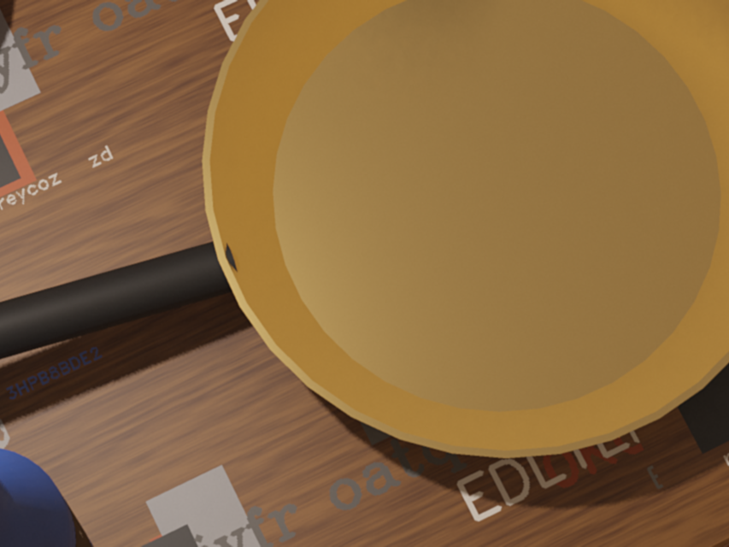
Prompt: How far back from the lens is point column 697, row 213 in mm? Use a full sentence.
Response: Seen from the camera, point column 697, row 213 lies at a depth of 1053 mm.

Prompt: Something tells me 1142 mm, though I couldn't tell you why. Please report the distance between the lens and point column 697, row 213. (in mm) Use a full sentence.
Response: Measured from the camera, point column 697, row 213 is 1053 mm away.

